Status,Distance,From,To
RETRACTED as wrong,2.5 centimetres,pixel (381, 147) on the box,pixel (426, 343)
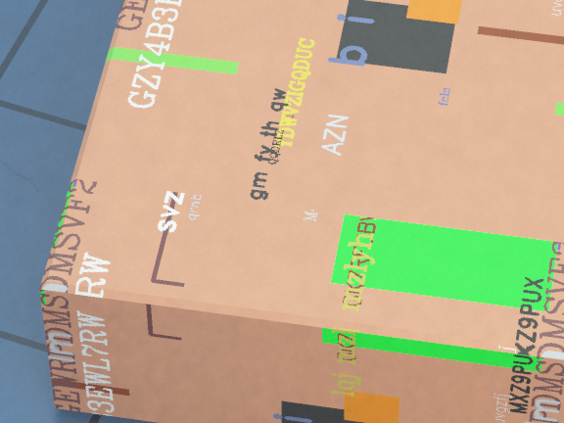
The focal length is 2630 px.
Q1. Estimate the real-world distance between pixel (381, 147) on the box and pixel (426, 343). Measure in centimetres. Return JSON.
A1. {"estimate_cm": 3}

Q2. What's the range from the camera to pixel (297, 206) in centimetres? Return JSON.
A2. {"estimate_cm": 32.6}

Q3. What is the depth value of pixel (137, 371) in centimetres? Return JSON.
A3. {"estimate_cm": 33}

